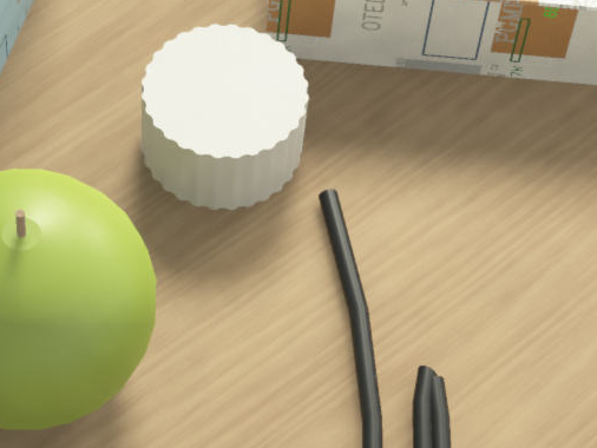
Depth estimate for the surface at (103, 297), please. 585 mm
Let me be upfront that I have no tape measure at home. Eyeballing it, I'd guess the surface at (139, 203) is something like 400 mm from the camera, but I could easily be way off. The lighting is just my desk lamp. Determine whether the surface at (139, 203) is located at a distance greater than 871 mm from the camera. no
